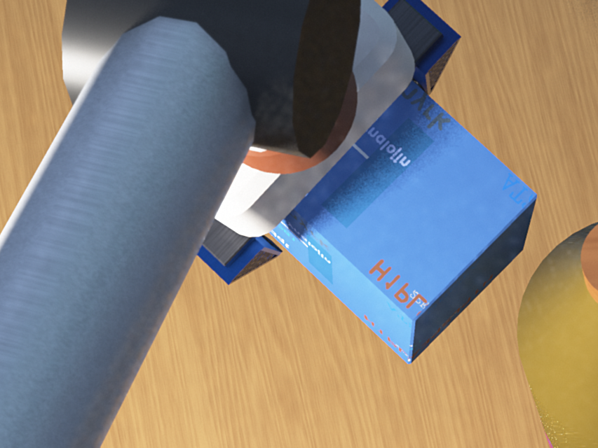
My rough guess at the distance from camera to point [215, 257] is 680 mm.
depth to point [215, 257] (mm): 821
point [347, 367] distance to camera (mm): 1138
